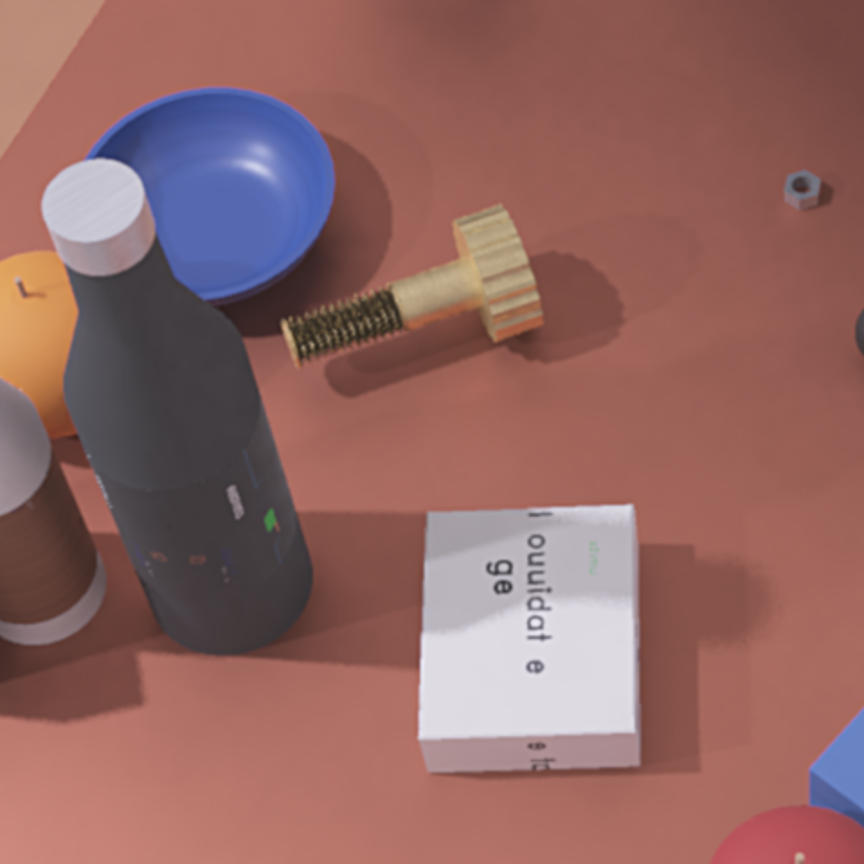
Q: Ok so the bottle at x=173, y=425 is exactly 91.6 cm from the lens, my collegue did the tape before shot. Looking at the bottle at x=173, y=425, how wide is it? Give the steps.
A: Distance ~ 91.6 cm (from the question)
Endpoints: (82, 440), (253, 372)
Apparent span = sqrt((253 - 82)**2 + (440 - 372)**2) = 184 px
Focal length ~ 2880 px
Actual span = distance * apparent span / focal length = 91.6 * 184 / 2880 = 5.9 cm
